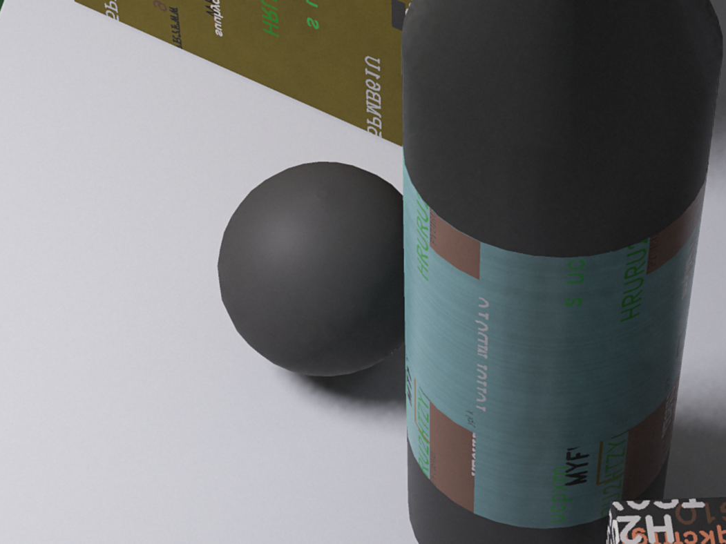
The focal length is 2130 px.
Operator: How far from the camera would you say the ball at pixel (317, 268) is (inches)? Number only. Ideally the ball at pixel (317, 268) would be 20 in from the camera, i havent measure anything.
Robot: 24.8
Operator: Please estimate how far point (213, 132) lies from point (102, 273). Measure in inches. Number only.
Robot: 2.9
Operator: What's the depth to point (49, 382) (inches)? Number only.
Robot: 26.7
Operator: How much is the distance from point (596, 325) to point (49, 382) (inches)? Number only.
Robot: 8.7
